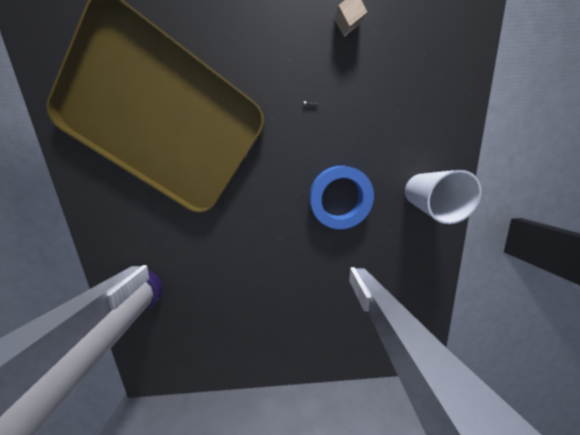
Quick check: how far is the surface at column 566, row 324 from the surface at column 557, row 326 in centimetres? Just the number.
7
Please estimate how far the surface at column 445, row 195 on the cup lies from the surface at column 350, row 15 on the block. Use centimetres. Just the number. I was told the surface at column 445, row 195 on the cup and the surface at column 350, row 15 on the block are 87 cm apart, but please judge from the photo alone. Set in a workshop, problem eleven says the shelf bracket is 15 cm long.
32
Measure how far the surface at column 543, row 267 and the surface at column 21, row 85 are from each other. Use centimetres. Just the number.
218
